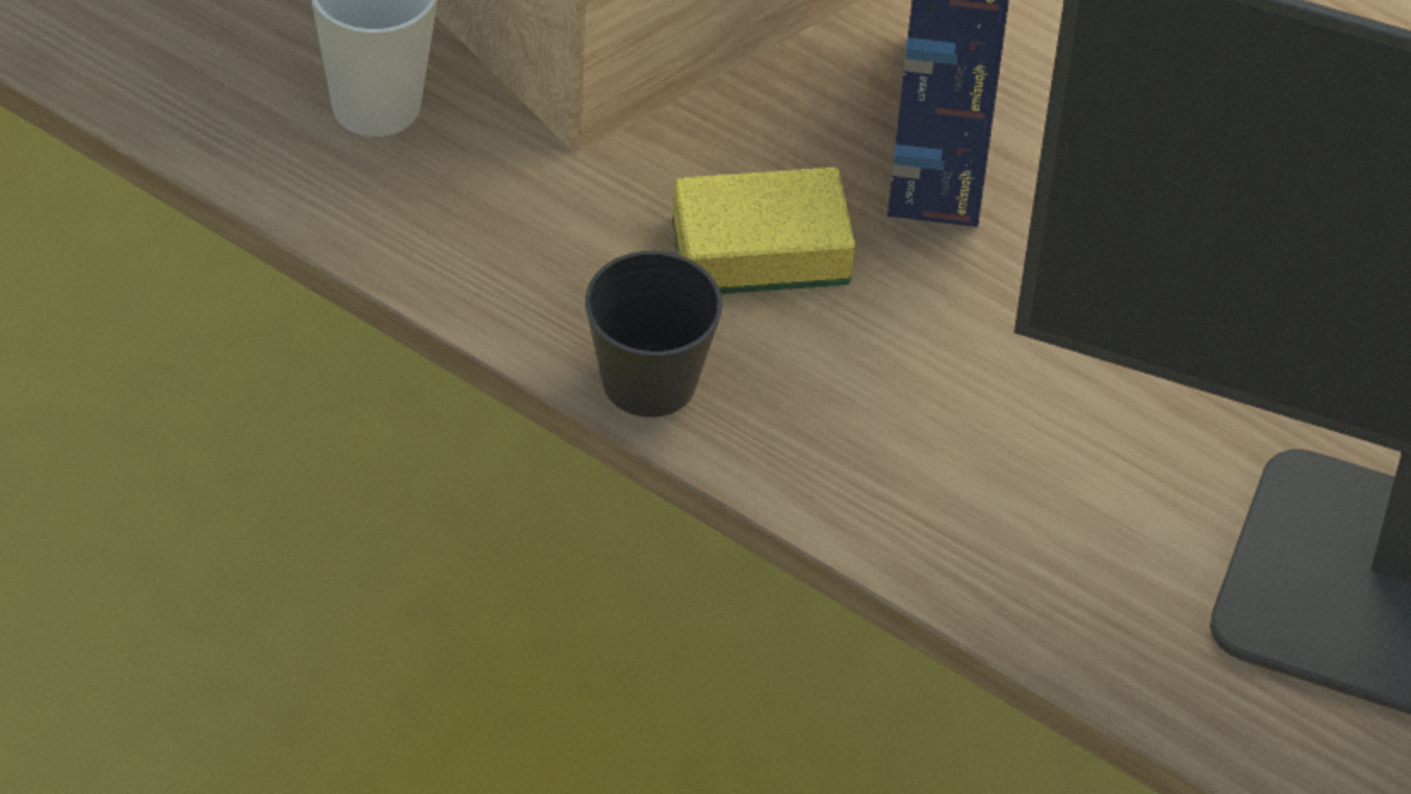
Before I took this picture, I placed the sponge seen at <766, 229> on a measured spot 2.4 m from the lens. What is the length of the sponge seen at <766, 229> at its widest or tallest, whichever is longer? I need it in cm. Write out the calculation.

Depth ≈ 240.0 cm (from the question)
Edges: (675, 237), (851, 225)
Span in pixels = √((851 - 675)² + (237 - 225)²) = 176 px
Focal length ≈ 4300 px
Actual span = depth × span in pixels / focal length = 240.0 × 176 / 4300 = 9.8 cm
